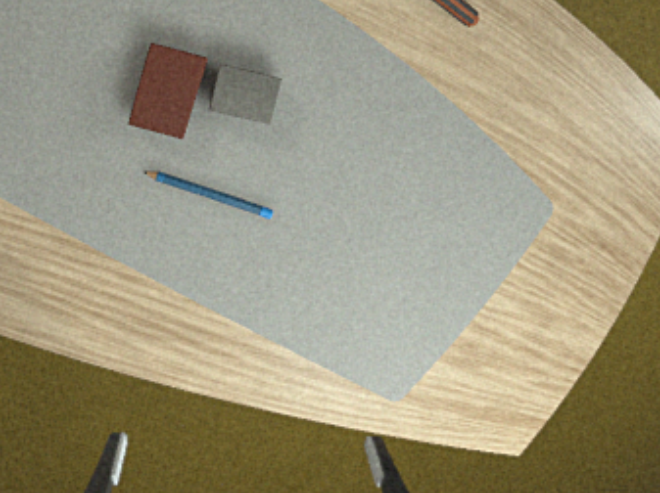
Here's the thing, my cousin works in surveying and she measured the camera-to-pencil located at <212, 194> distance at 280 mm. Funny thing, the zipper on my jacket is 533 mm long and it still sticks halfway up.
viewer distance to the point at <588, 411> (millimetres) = 1370
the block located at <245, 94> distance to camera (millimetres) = 250
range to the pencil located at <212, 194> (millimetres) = 280
